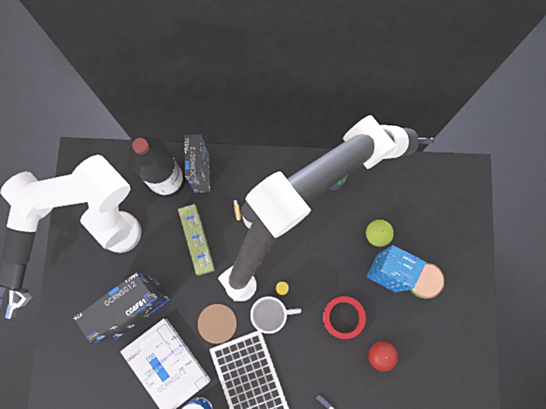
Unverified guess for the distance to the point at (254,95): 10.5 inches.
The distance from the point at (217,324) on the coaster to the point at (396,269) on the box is 18 inches.
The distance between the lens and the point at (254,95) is 67.3 inches.
